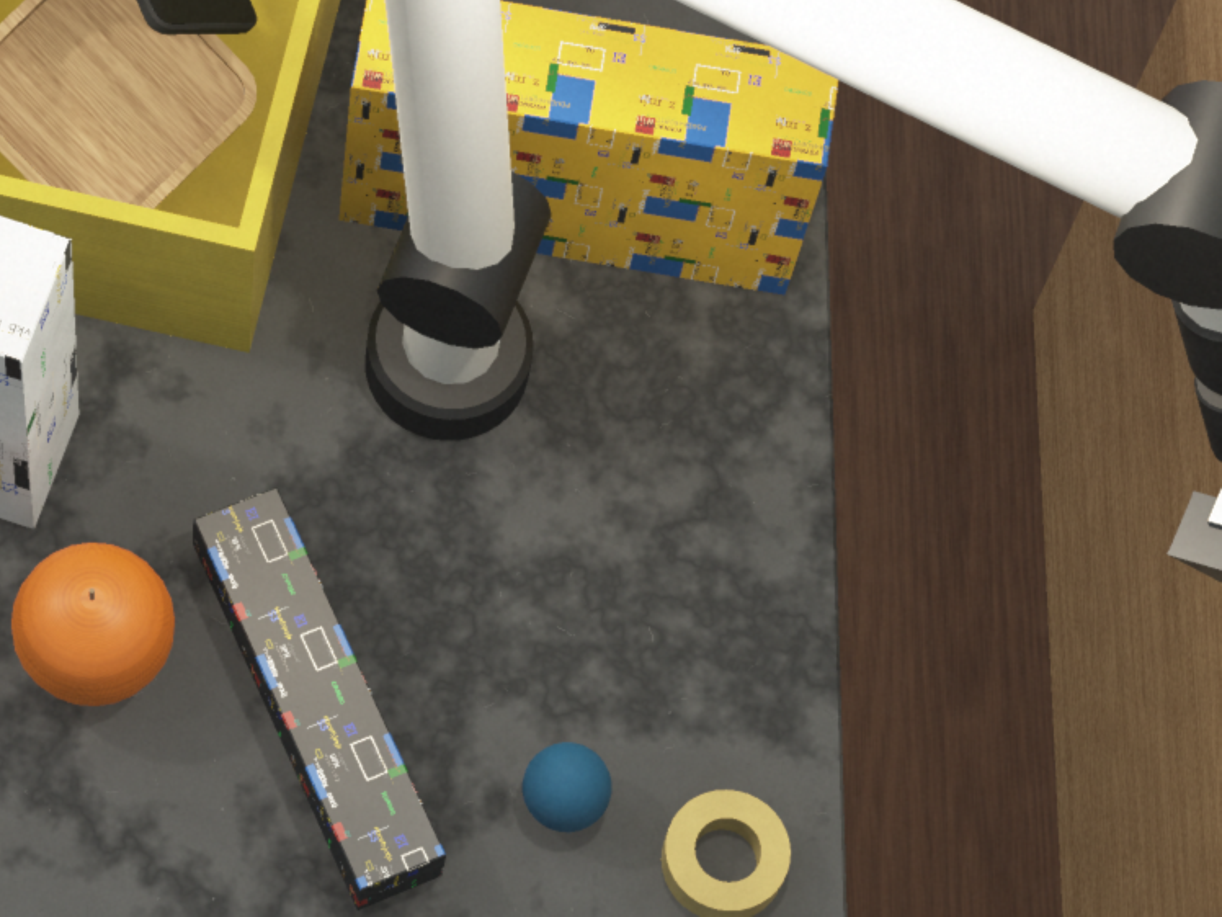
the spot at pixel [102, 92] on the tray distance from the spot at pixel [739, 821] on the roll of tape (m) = 0.49
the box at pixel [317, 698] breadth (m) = 0.05
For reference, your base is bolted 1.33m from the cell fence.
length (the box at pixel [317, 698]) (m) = 0.21
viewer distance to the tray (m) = 2.12
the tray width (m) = 0.12
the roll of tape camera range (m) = 2.01
